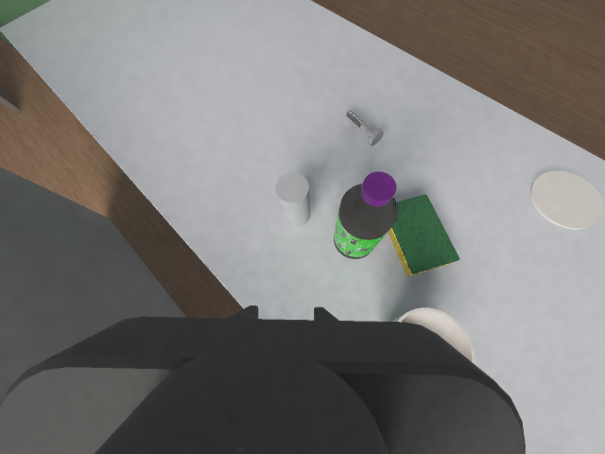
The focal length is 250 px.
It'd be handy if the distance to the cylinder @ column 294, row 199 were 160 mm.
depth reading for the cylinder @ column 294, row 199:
310 mm
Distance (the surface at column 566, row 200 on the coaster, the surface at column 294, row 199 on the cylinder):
422 mm
